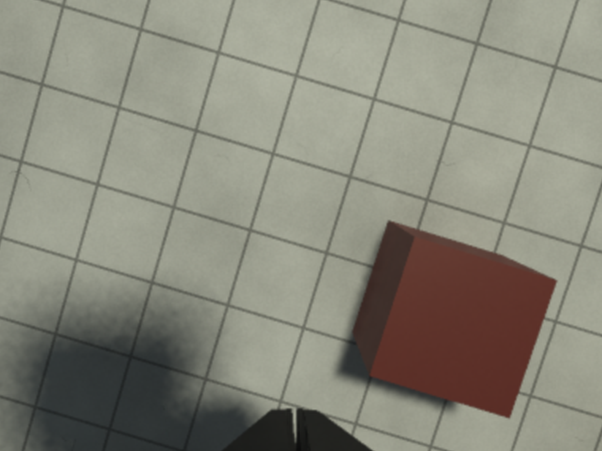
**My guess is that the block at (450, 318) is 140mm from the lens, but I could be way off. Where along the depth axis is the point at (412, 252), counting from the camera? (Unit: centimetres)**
Roughly 17.3 centimetres.

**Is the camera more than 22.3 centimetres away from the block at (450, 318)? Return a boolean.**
False

